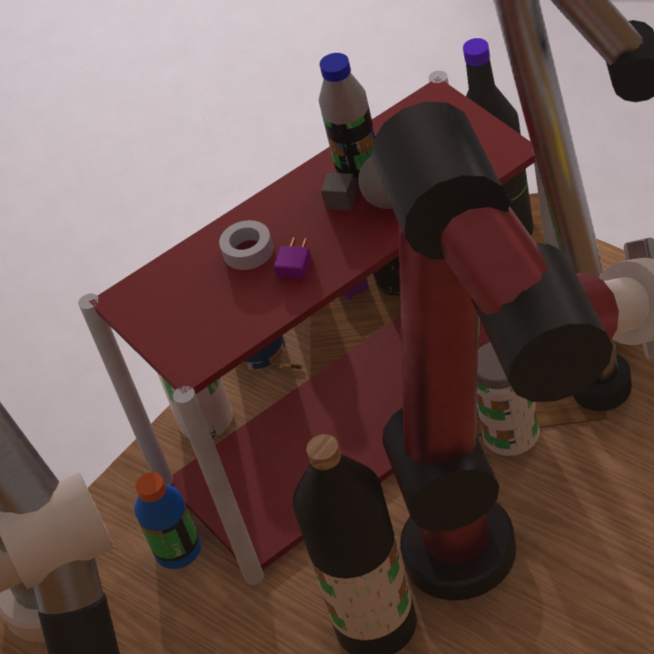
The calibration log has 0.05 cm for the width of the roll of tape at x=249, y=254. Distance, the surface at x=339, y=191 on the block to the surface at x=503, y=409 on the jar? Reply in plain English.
~0.31 metres
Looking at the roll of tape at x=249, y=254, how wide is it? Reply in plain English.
0.05 cm can't be right. It looks like about 0.05 metres.
